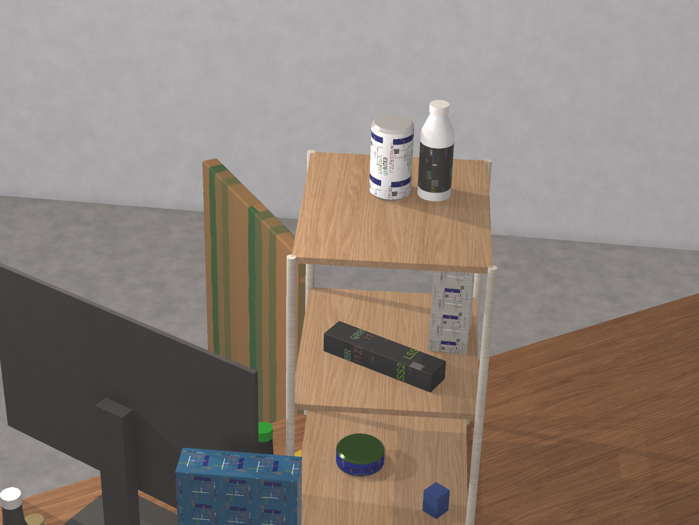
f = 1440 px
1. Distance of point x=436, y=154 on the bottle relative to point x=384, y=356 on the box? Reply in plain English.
I get 0.3 meters.
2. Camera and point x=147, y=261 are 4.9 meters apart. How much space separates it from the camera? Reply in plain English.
The answer is 4.9 meters.
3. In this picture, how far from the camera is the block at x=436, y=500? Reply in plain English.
The camera is 2.4 meters from the block at x=436, y=500.
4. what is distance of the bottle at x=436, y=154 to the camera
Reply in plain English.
The depth is 2.2 meters.
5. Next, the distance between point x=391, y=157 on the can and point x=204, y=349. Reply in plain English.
Straight line: 0.4 meters.
